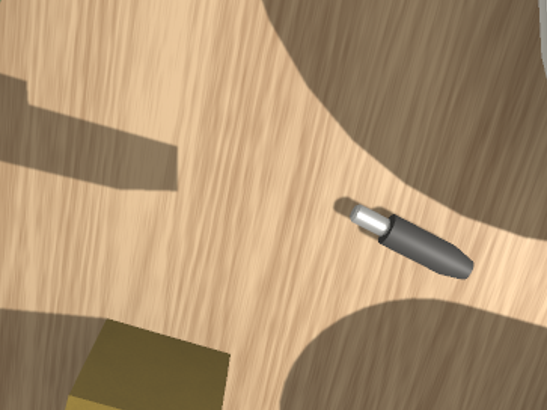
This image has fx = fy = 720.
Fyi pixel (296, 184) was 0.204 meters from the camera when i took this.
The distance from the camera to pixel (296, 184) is 0.204 meters.
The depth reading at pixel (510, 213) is 0.205 meters.
